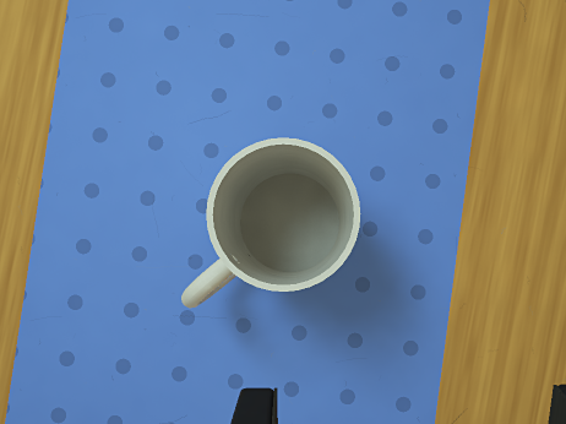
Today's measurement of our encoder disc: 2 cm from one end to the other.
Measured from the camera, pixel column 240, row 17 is 37 cm away.
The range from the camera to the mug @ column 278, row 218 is 35 cm.
